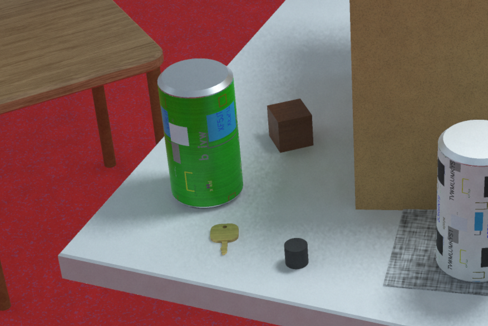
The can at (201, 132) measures 6.4 cm across.
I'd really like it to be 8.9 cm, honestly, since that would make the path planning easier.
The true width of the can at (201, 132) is 6.4 cm.
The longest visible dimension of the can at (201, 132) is 13.3 cm.
